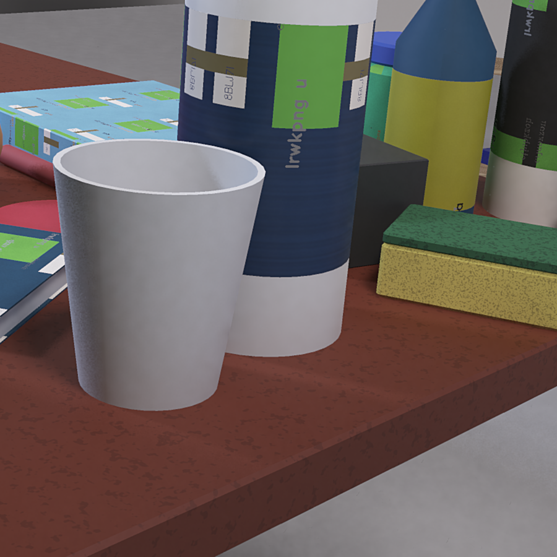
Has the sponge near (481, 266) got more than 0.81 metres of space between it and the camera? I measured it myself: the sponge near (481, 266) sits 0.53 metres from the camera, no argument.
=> nope
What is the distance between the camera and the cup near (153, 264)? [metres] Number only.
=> 0.4
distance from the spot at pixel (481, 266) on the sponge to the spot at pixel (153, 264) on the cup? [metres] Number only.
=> 0.19
